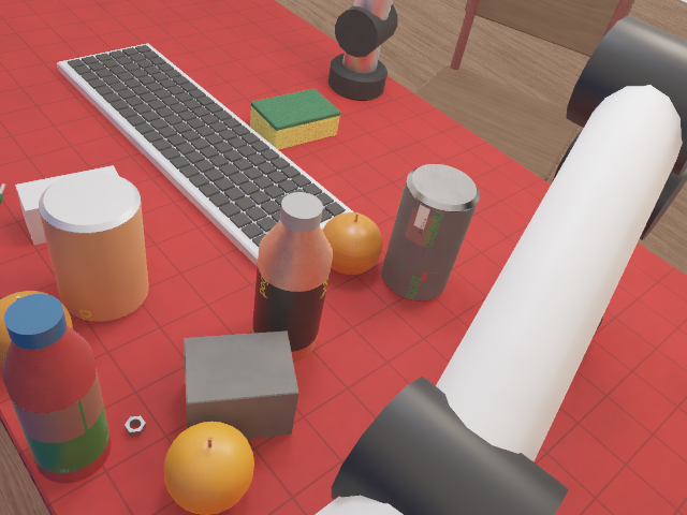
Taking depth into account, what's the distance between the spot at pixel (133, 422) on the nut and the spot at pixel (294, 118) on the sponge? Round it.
~0.41 m.
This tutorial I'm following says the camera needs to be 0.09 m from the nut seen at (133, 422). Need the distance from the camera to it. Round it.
~0.47 m.
